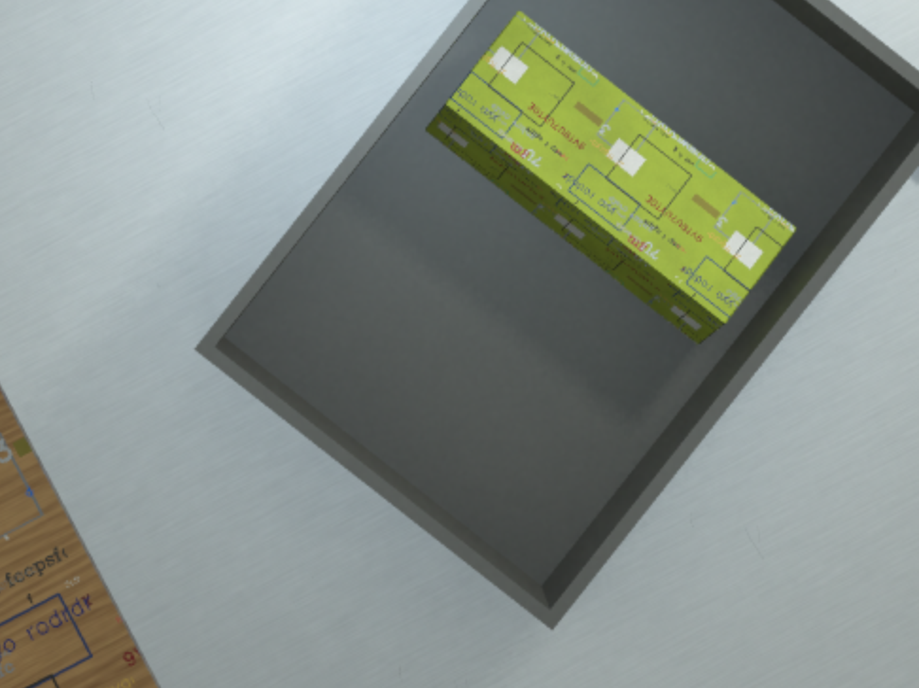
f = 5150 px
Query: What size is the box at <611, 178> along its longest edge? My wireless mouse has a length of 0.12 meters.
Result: 0.21 meters.
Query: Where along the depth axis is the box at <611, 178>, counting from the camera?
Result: 3.02 meters.
